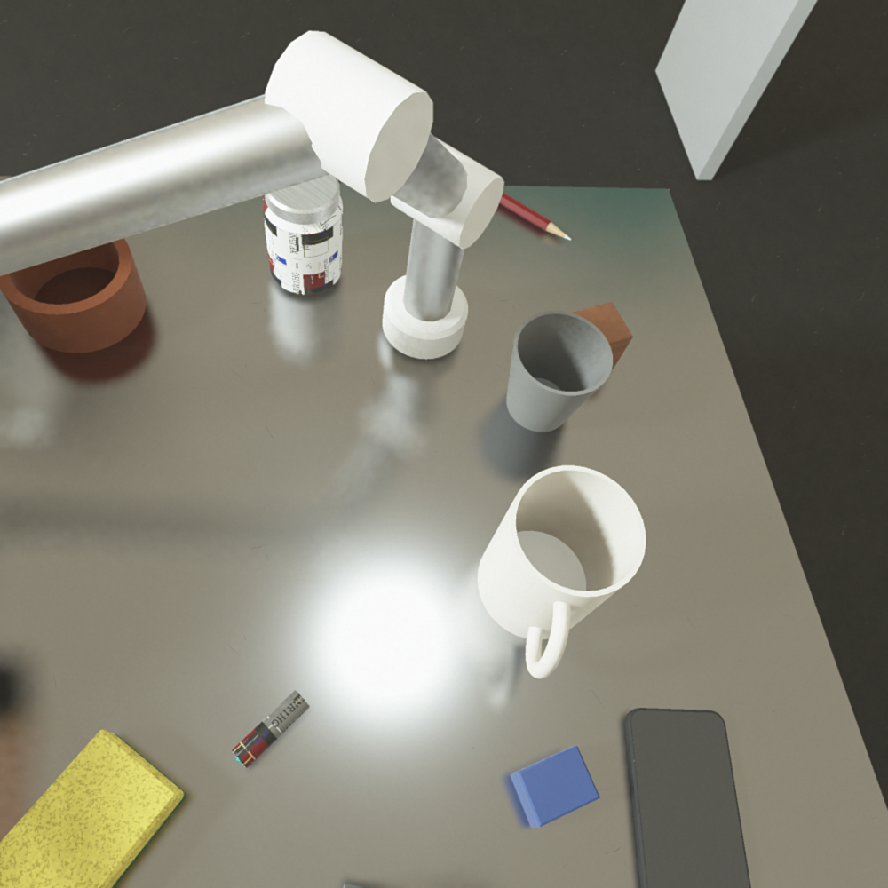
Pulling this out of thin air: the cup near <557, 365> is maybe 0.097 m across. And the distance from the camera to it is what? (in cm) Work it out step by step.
Real span: about 9.1 cm
Endpoints: (508, 407), (592, 323)
Apparent span = sqrt((592 - 508)^2 + (407 - 323)^2) = 119 px
Focal length: about 730 px
Distance from the camera = focal length * real span / apparent span = 730 * 9.1 / 119 = 55.8 cm
